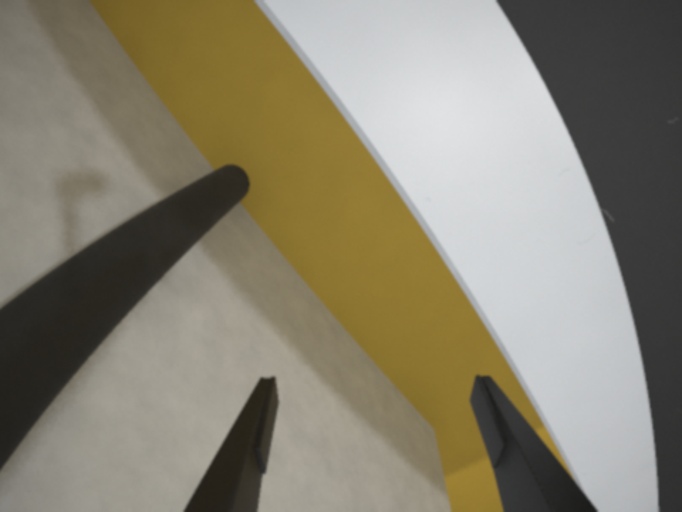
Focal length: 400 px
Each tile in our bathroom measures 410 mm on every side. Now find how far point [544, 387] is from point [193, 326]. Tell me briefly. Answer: Just about 473 mm.
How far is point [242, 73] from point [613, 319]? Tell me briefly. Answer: 842 mm
